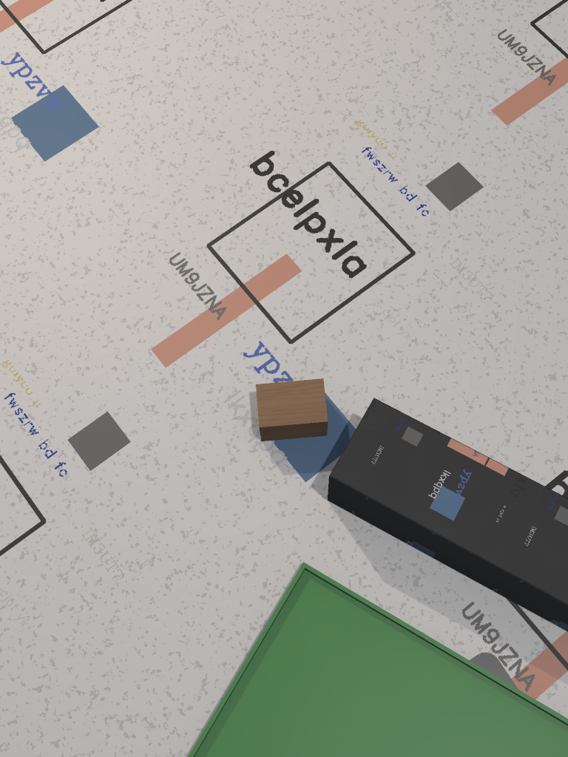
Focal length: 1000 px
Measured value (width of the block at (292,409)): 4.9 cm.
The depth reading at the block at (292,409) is 73.1 cm.
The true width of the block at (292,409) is 4.9 cm.
